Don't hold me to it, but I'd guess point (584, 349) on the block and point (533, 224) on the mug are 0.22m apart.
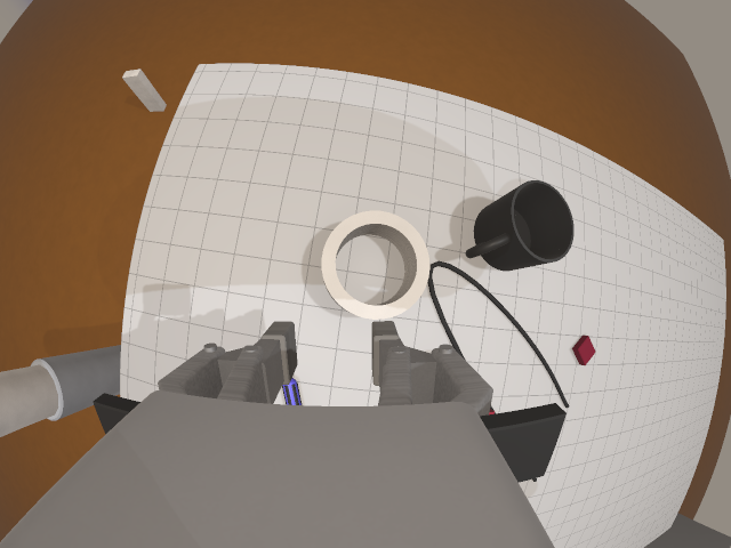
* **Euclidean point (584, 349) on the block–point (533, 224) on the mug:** 0.188m.
